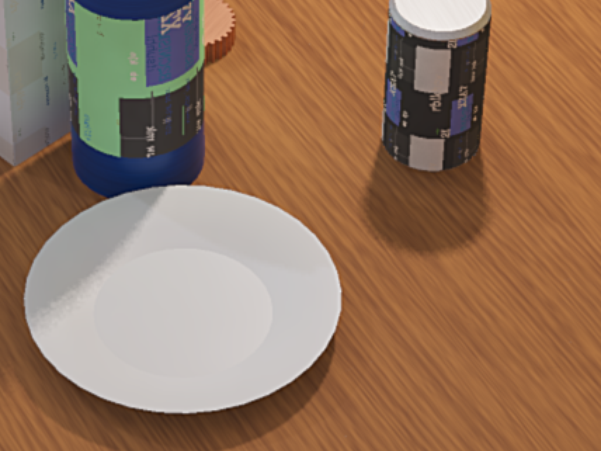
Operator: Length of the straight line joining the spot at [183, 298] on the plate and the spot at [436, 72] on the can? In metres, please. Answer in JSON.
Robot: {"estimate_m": 0.22}
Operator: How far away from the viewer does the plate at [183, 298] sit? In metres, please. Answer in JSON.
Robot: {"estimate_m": 1.73}
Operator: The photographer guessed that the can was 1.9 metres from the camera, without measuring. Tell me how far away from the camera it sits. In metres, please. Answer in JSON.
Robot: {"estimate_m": 1.76}
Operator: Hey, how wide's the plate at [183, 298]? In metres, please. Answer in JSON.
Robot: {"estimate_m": 0.2}
